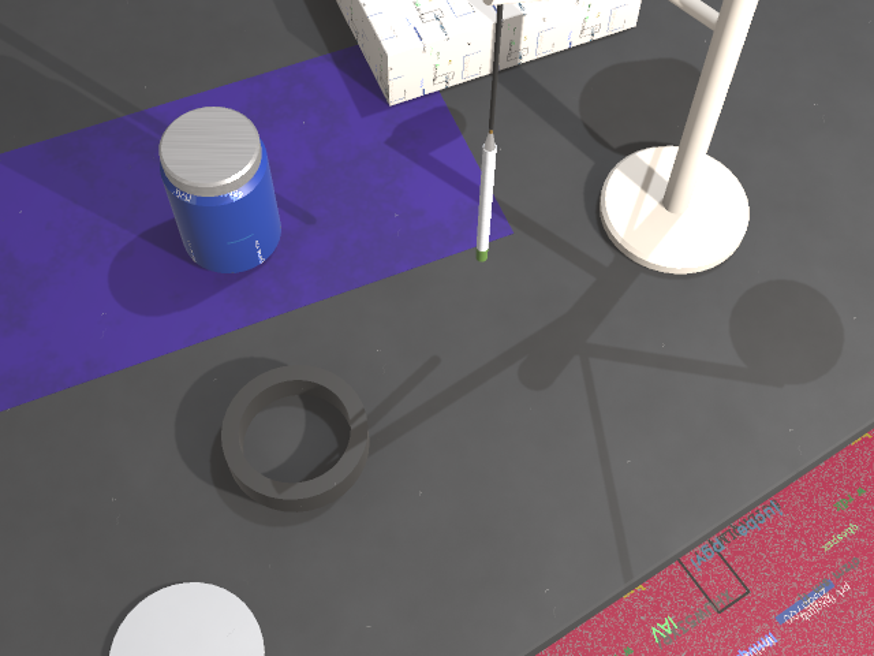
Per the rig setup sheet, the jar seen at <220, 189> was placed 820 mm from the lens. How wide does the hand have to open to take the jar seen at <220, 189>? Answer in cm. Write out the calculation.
Distance from the camera ≈ 82.0 cm (given)
Endpoints: (170, 200), (270, 179)
Span in pixels = √((270 − 170)² + (200 − 179)²) = 102 px
Focal length ≈ 1180 px
Actual span = distance from the camera × span in pixels ÷ focal length = 82.0 × 102 ÷ 1180 = 7.1 cm
